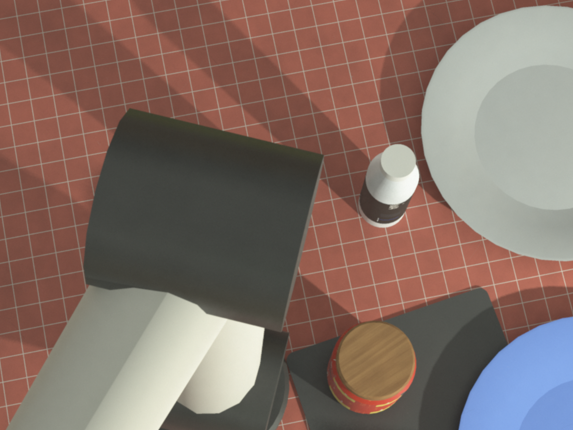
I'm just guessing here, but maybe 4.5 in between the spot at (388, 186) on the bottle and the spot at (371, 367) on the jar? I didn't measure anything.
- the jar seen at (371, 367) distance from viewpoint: 43.1 in
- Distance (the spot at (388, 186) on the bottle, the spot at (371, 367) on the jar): 6.2 in
